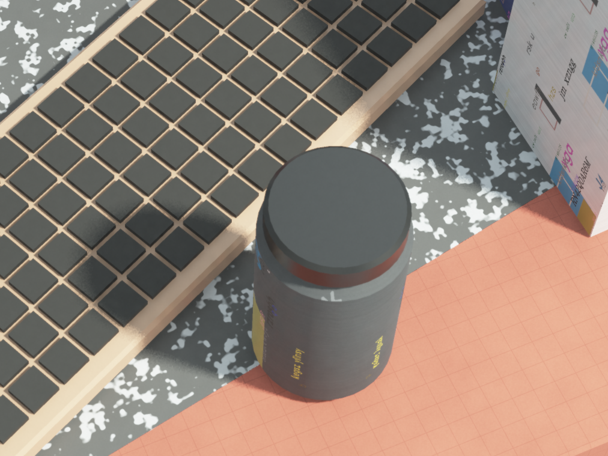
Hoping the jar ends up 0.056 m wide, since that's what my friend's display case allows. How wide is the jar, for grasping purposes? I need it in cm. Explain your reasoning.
Distance from the camera ~ 71.9 cm
Endpoints: (255, 258), (404, 287)
Apparent size = sqrt((404 - 255)**2 + (287 - 258)**2) = 152 px
Focal length ~ 1770 px
Physical size = distance from the camera * apparent size / focal length = 71.9 * 152 / 1770 = 6.2 cm
